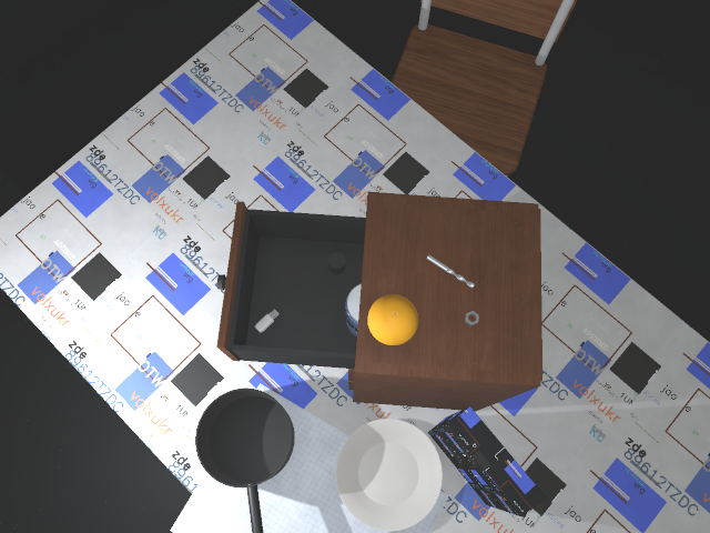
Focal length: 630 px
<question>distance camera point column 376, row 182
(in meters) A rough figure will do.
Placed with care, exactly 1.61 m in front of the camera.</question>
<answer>1.61</answer>
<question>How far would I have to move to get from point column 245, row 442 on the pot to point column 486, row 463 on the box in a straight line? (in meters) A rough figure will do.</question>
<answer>0.57</answer>
